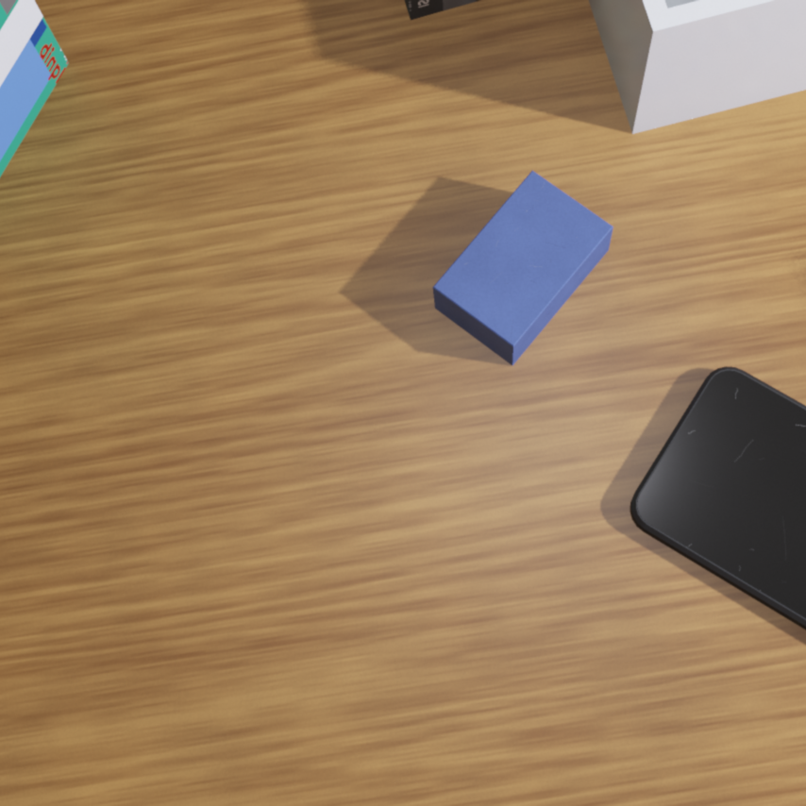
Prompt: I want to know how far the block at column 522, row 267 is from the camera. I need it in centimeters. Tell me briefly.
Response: The z-distance from the camera to the block at column 522, row 267 is 52.1 centimetres.

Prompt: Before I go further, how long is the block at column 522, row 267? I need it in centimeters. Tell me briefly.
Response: The overall length of the block at column 522, row 267 works out to 6.2 centimetres.

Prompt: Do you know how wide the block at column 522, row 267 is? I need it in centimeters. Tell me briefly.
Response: The block at column 522, row 267 has a width of 4 centimetres.

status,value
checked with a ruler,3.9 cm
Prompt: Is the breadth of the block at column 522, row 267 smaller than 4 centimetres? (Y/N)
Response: Y.

